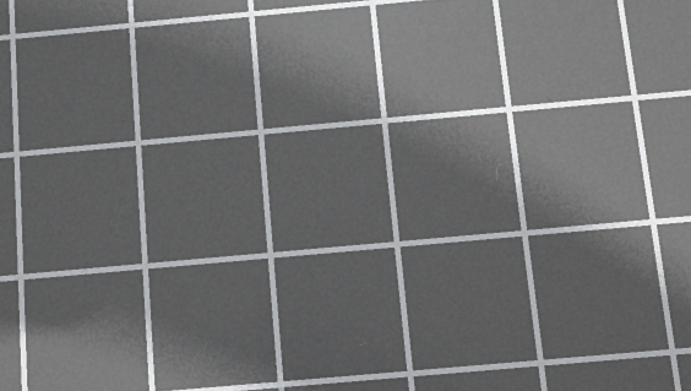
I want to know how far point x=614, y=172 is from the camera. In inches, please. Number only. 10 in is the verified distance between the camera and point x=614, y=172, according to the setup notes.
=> 10
